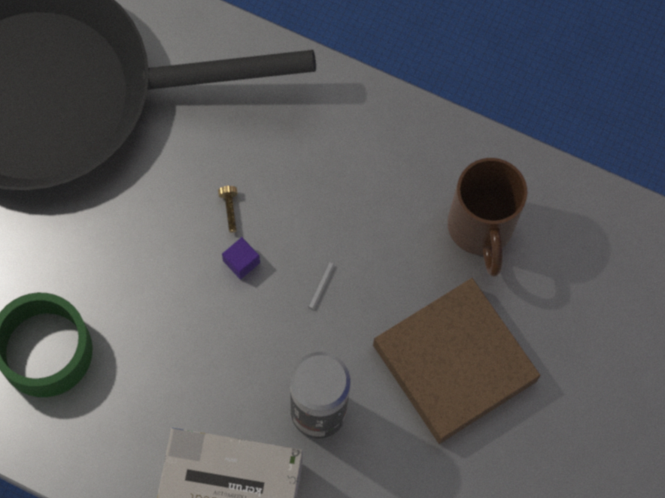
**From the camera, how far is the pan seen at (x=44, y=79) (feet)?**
around 5.2 feet

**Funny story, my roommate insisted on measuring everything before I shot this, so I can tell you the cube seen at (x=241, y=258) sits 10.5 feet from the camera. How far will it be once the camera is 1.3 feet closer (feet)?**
9.2 feet

